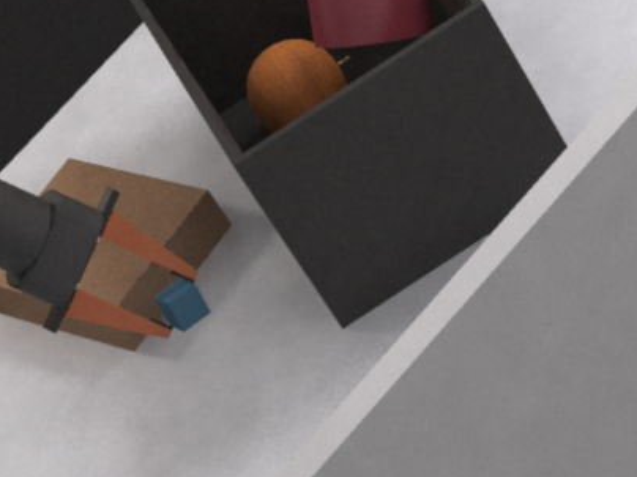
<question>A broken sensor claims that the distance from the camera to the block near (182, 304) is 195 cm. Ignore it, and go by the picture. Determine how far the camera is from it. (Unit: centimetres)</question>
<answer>Approx. 228 cm.</answer>
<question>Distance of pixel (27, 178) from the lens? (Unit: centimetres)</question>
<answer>Approx. 265 cm.</answer>
